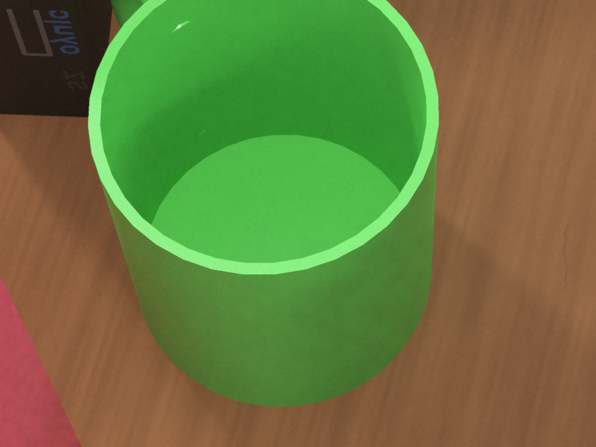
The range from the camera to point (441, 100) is 63.2 cm.
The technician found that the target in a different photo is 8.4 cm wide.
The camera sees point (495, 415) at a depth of 59.3 cm.
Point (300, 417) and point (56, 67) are 12.3 cm apart.
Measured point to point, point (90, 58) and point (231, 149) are 5 cm apart.
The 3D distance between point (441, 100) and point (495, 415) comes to 10.1 cm.
